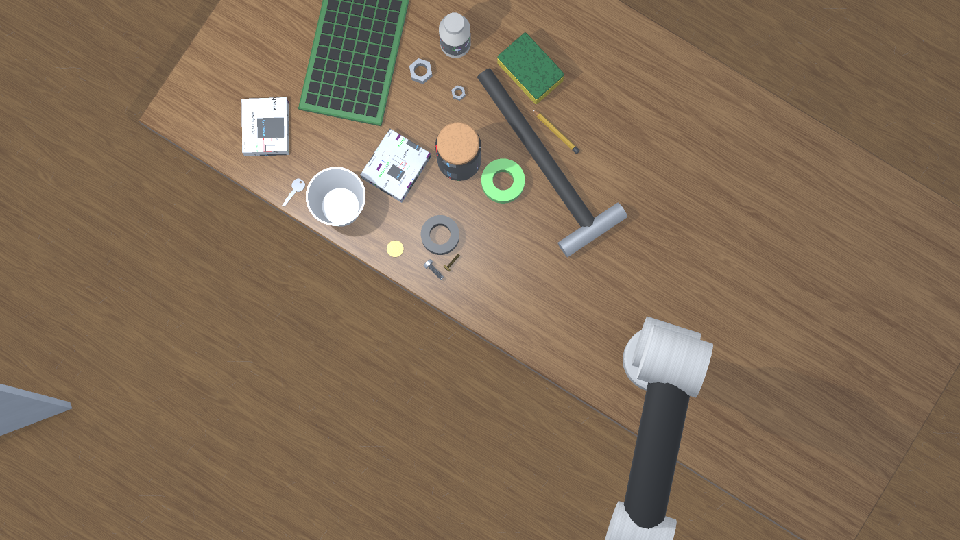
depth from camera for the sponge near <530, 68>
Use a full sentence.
The distance between the lens and the sponge near <530, 68> is 8.5 ft.

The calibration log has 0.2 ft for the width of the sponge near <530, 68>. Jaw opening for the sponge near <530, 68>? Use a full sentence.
The width across the sponge near <530, 68> works out to 0.2 ft.

